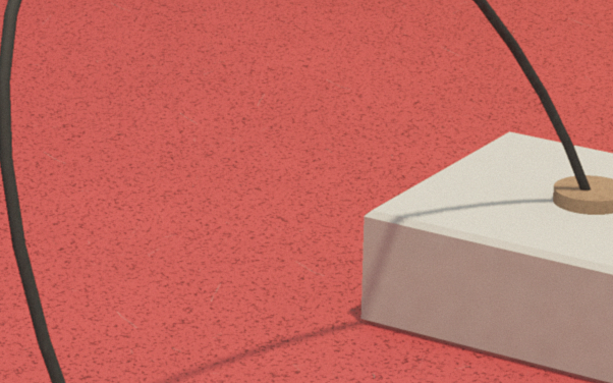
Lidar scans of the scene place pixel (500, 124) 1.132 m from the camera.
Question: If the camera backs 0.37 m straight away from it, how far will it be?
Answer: It works out to 1.502 m.

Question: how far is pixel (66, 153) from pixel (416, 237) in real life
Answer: It comes to 0.228 m.

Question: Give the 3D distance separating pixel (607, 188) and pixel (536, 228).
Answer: I get 0.037 m.

